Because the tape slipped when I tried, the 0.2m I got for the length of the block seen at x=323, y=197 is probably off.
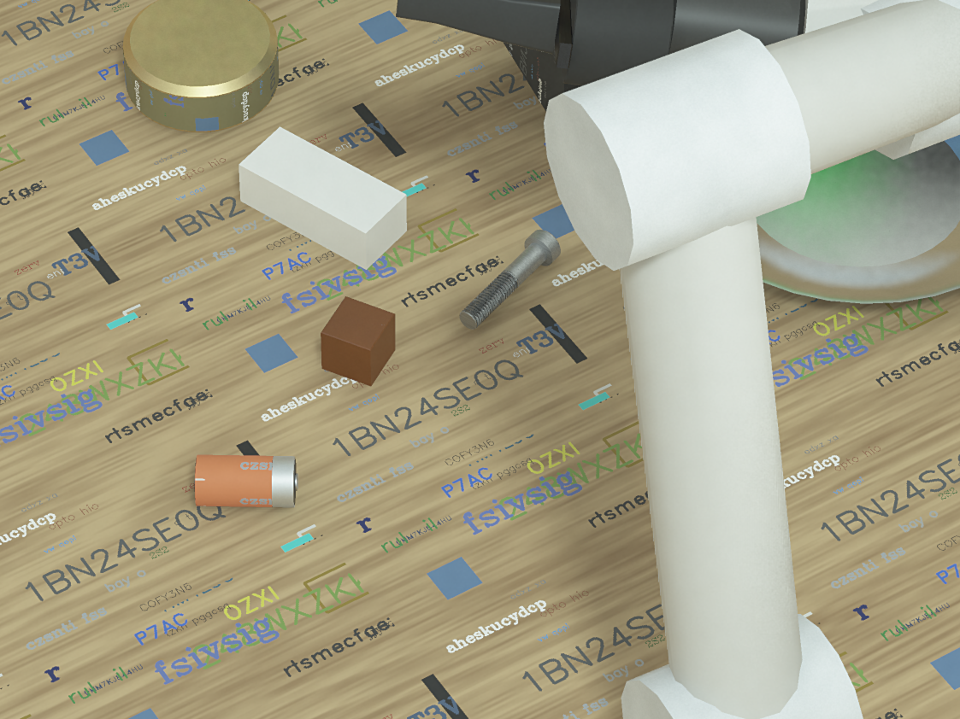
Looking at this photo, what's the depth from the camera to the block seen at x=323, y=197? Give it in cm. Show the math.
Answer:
True span ≈ 9.3 cm
Edges: (247, 156), (398, 238)
Apparent span = √((398 − 247)² + (238 − 156)²) = 172 px
Focal length ≈ 4290 px
Distance = focal length × true span ÷ apparent span = 4290 × 9.3 ÷ 172 = 232.0 cm
